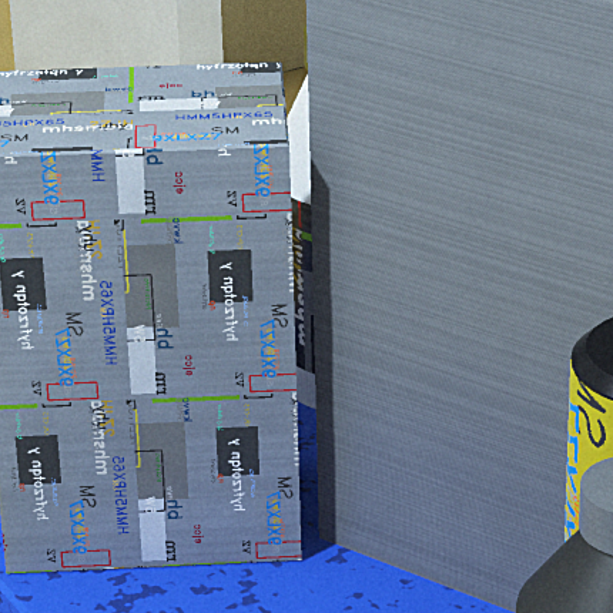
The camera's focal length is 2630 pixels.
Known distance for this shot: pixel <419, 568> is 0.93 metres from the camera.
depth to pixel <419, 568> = 0.93 metres.
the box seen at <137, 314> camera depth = 0.89 metres.
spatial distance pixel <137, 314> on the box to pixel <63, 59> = 2.128 metres.
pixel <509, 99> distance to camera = 0.821 metres.
